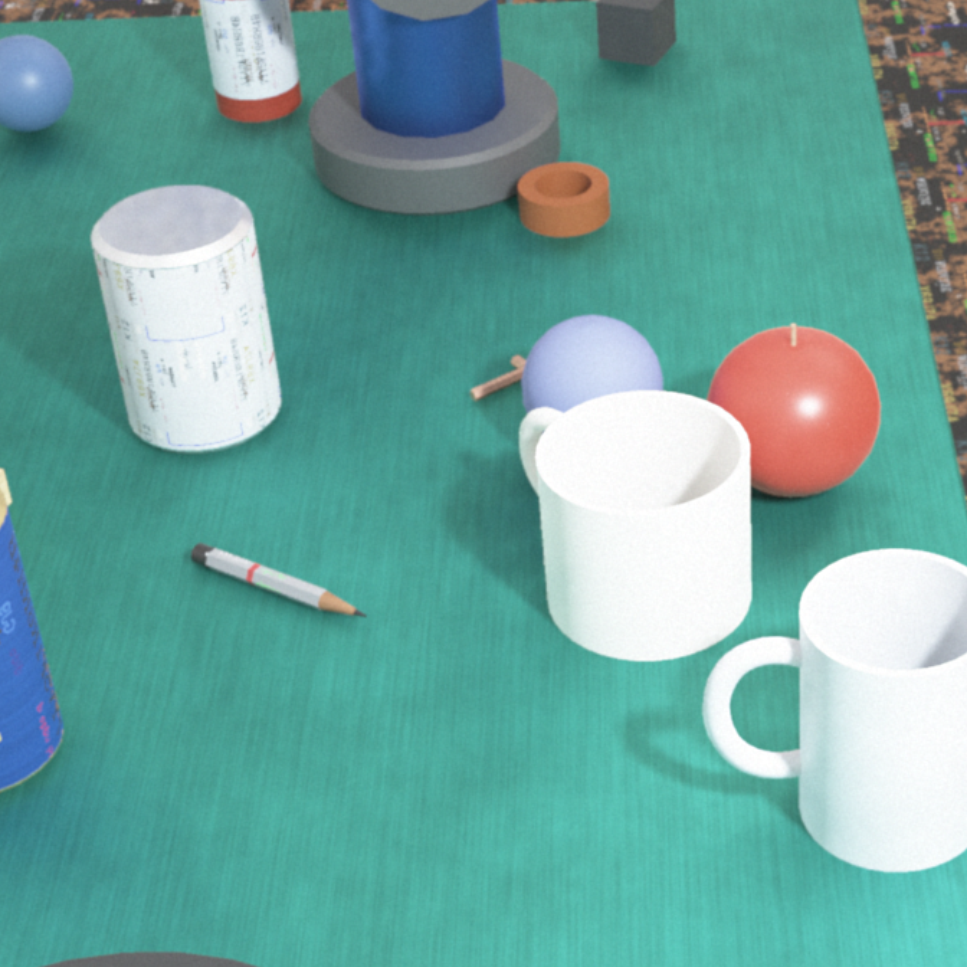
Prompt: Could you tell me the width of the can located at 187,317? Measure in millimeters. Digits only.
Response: 72

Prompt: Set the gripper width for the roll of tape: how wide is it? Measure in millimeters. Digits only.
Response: 49

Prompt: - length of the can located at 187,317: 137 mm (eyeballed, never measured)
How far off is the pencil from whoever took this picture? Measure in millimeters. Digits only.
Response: 1001

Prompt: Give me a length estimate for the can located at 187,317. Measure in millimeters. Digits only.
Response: 126

